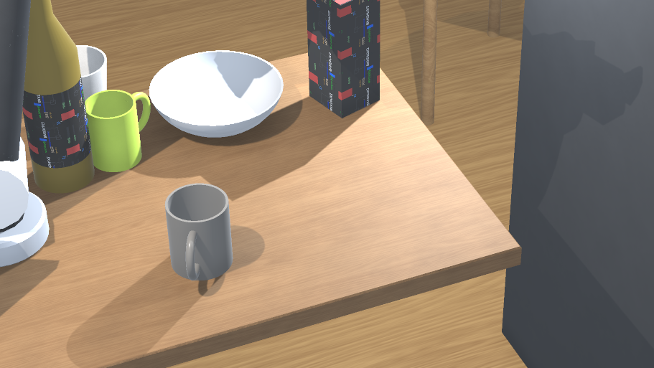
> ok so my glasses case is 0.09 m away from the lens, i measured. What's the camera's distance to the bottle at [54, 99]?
1.87 m
